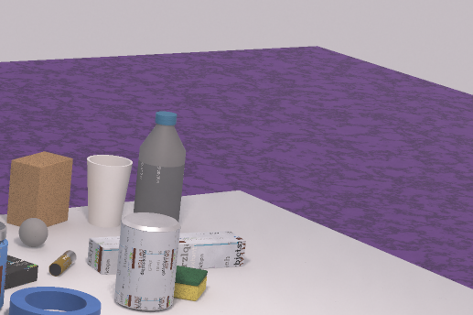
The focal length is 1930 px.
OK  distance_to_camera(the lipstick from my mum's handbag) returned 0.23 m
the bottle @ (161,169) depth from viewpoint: 2.7 m.
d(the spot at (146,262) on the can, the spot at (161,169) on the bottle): 0.3 m.
